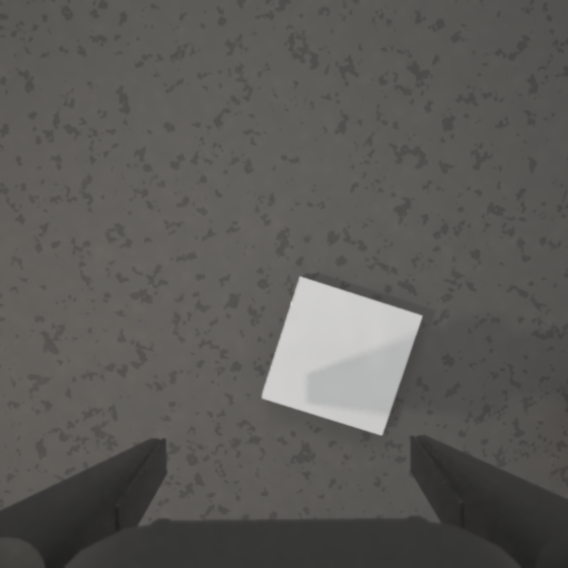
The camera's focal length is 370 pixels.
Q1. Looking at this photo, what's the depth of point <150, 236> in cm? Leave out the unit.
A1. 15.9

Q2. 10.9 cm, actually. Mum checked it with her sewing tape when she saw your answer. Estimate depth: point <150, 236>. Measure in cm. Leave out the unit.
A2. 10.9

